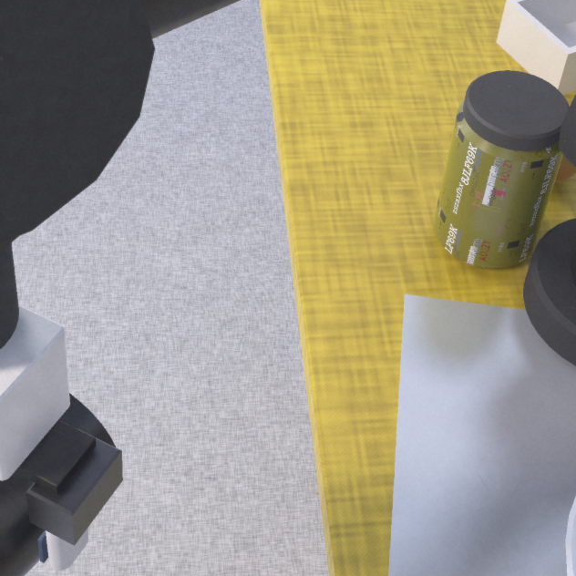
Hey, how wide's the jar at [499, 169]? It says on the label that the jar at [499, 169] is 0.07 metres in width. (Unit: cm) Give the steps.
Physical size = 7.0 cm (from the question)
No estimate is needed, so the answer is 7.0 cm.
